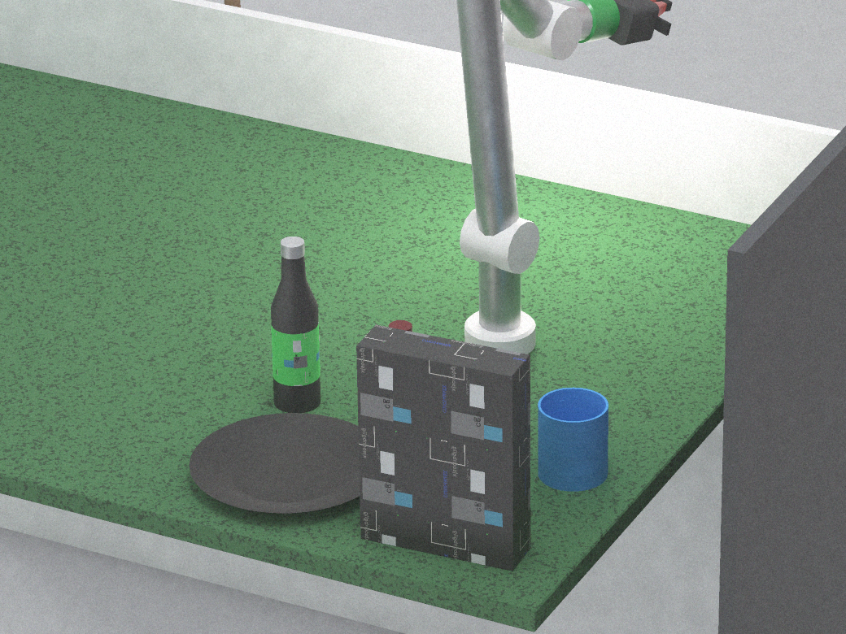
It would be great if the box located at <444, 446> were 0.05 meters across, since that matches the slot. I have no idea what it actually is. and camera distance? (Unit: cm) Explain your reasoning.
Actual size ≈ 21.0 cm
Edges: (359, 448), (529, 448)
Apparent size = 529 - 359 = 170 px
Focal length ≈ 4250 px
Depth = focal length * actual size / apparent size = 4250 * 21.0 / 170 = 525.0 cm
